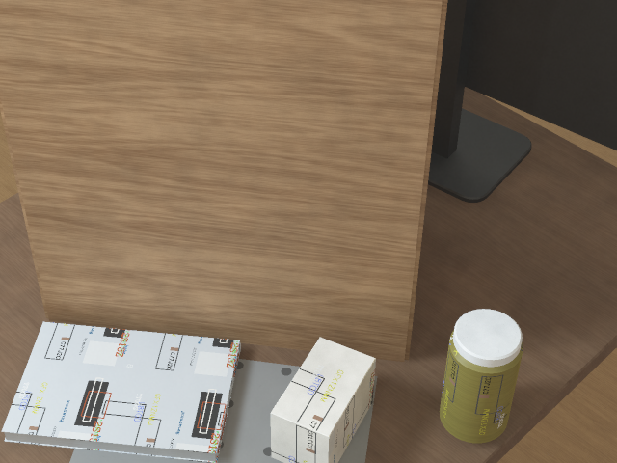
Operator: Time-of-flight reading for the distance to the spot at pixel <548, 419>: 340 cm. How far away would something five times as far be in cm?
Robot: 1700
